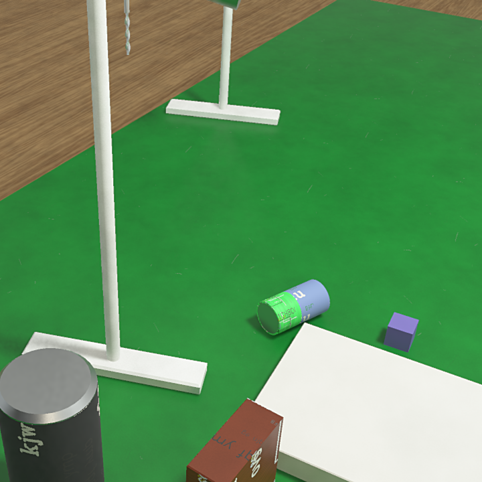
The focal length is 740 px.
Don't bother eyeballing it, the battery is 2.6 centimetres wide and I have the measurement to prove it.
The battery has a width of 2.6 centimetres.
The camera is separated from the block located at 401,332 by 53.2 centimetres.
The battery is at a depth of 54.5 centimetres.
